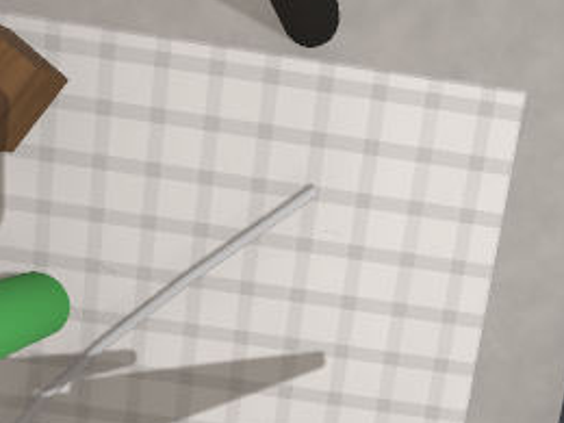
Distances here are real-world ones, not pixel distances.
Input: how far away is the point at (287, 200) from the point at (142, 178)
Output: Approximately 6 centimetres.
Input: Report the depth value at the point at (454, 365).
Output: Approximately 21 centimetres.
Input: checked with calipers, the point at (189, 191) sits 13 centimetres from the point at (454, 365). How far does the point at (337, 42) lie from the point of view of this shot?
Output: Approximately 74 centimetres.
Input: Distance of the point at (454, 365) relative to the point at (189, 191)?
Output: 13 centimetres.
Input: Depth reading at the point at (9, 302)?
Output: Approximately 19 centimetres.
